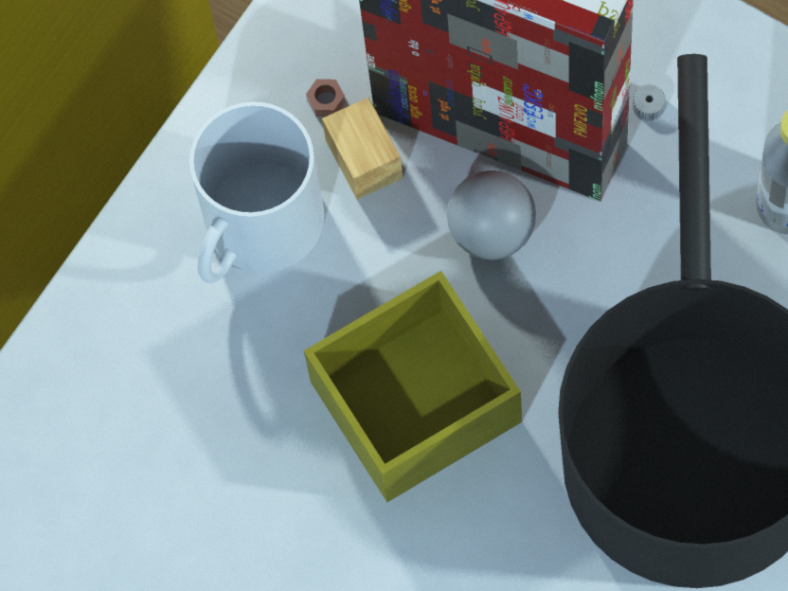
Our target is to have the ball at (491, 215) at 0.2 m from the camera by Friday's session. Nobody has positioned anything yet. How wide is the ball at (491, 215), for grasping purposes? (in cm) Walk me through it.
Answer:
Distance from the camera ≈ 251.7 cm
Edge pixels: (447, 214), (535, 214)
Size in the image = 535 − 447 = 88 px
Focal length ≈ 3400 px
Actual size = distance from the camera × size in the image ÷ focal length = 251.7 × 88 ÷ 3400 = 6.5 cm
